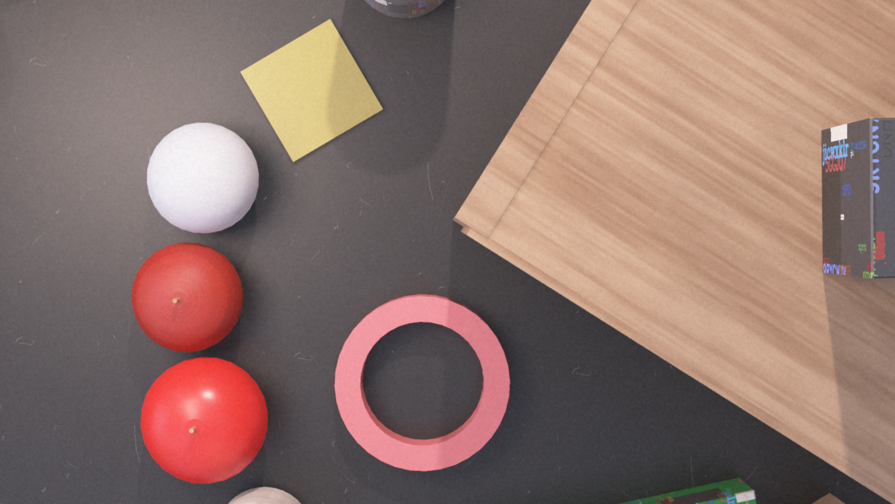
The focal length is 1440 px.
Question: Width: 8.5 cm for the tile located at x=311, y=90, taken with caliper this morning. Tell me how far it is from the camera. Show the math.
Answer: True span = 8.5 cm, as given
Edge pixels: (267, 116), (356, 64)
Span in the image = √((356 - 267)² + (116 - 64)²) = 103 px
Depth = focal length · true span / span in the image = 1440 · 8.5 / 103 = 118.8 cm
